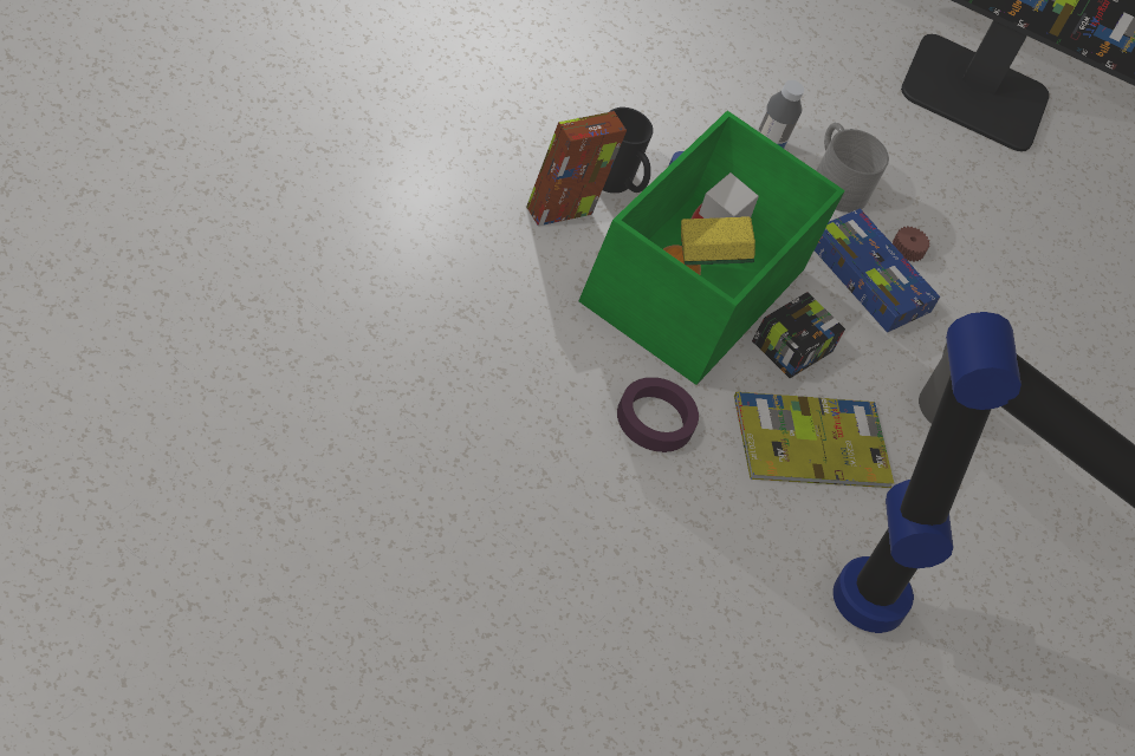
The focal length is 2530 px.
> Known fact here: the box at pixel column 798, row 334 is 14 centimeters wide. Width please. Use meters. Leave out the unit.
0.14
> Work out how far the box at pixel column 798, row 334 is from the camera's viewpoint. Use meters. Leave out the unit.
4.58
